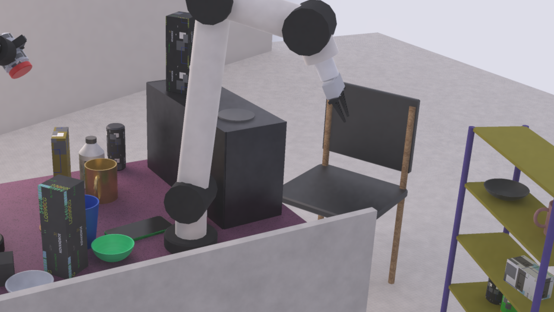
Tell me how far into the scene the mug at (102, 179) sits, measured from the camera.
2 m.
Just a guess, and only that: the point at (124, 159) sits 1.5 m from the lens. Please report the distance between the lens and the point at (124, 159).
Approximately 2.2 m.
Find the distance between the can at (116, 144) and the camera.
Looks like 2.2 m.
